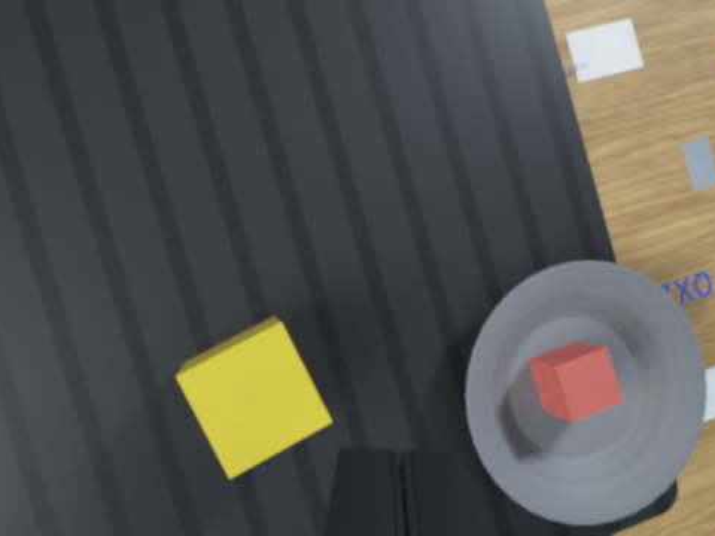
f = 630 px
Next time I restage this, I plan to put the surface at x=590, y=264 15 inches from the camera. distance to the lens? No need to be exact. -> ~14 inches
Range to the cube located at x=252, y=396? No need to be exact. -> ~11 inches
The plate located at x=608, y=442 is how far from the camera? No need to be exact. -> ~15 inches
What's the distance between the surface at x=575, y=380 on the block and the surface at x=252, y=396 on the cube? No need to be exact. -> ~7 inches
